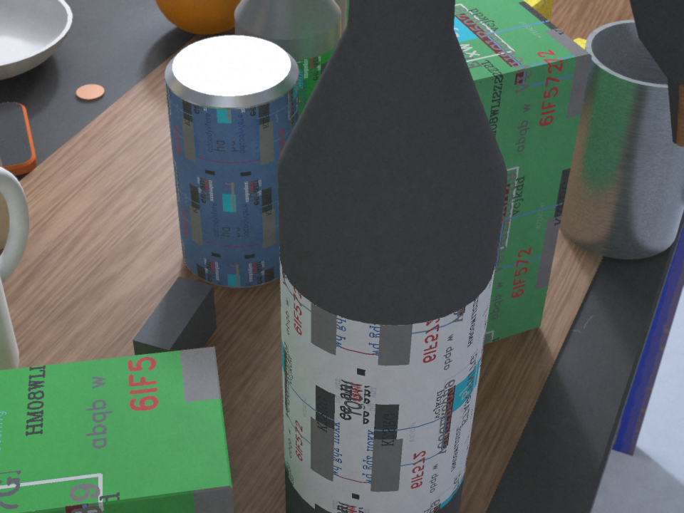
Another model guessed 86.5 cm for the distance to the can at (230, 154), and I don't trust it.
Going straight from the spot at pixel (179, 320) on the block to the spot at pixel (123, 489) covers 13.4 cm.
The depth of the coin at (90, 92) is 73.8 cm.
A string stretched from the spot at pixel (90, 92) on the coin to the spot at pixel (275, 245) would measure 23.8 cm.
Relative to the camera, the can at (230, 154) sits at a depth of 52.7 cm.
